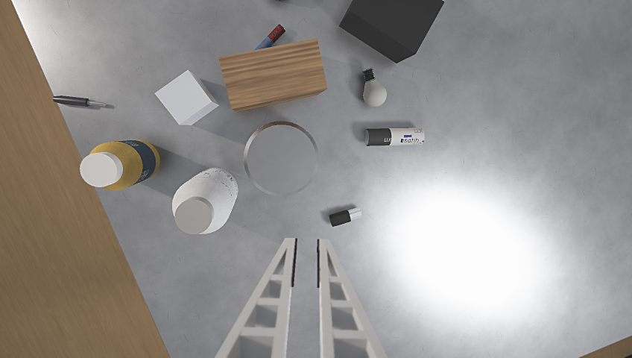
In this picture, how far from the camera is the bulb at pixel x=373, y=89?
39.7cm.
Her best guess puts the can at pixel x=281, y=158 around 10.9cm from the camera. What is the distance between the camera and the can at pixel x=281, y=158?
38.4cm.
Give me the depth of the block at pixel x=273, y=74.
33.9cm.
